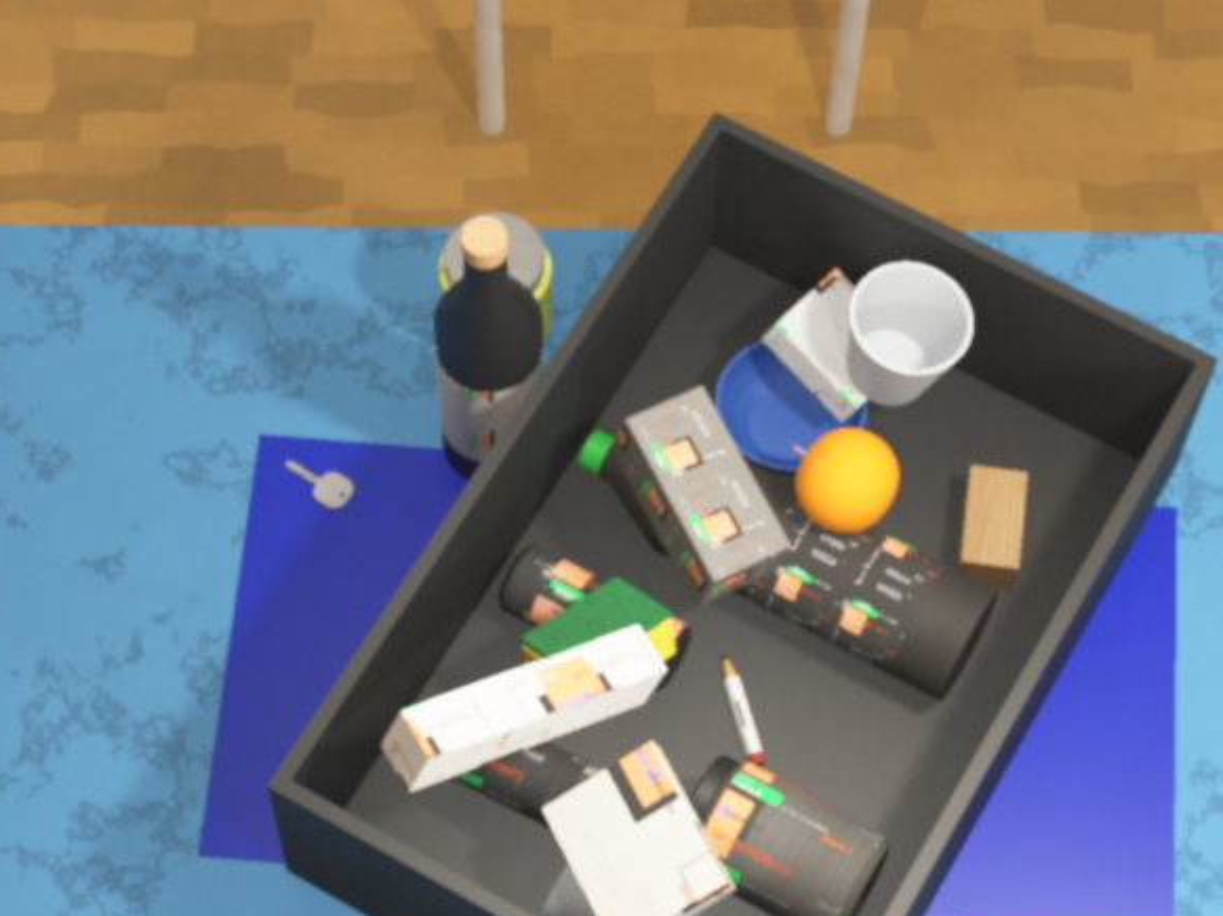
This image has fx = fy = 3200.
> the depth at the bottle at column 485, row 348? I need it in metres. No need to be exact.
2.2 meters
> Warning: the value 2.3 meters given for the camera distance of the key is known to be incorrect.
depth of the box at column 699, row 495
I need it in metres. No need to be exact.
2.2 meters
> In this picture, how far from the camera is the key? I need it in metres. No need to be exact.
2.4 meters
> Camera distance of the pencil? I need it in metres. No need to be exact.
2.3 meters
